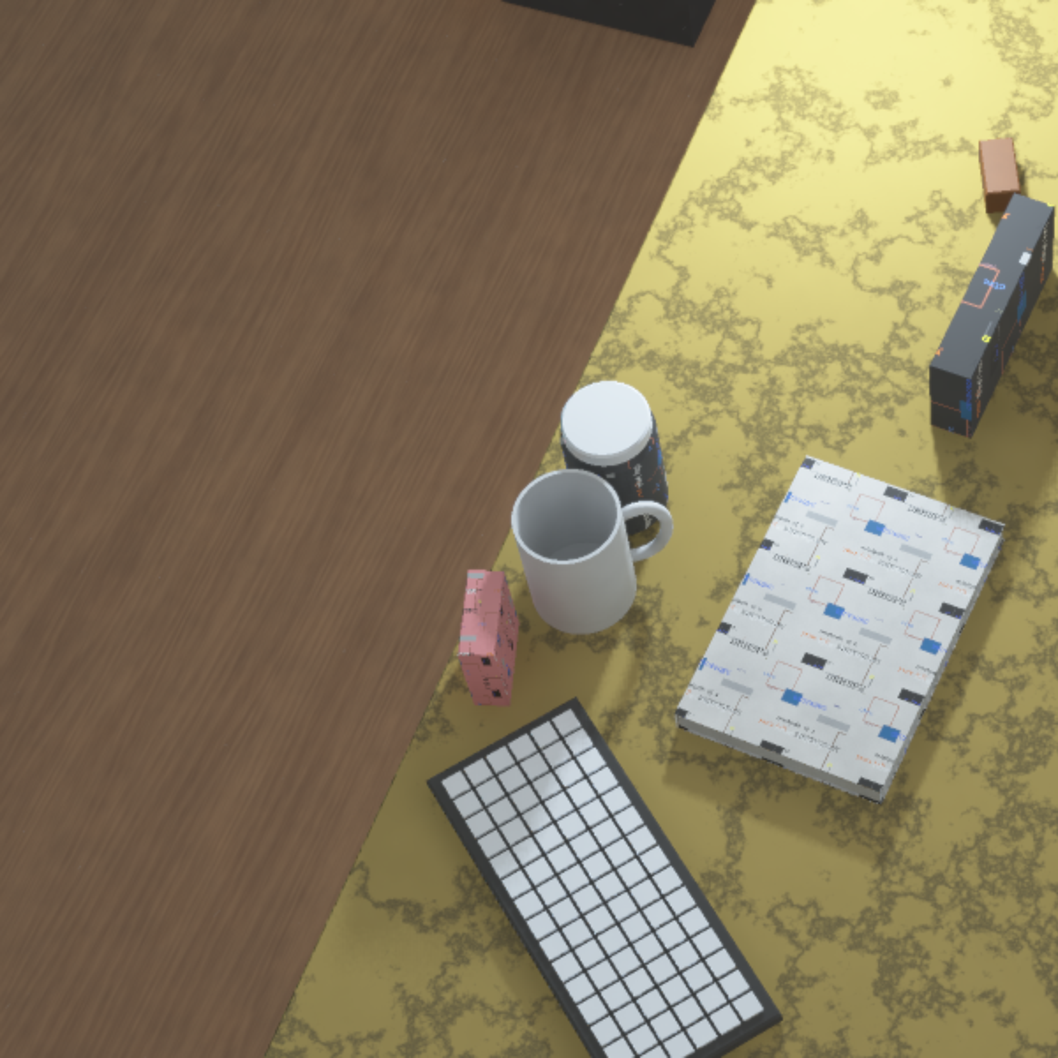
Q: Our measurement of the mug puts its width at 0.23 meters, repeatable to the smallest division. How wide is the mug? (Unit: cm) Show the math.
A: Physical span = 23.0 cm (as stated)
So the width is 23.0 cm.
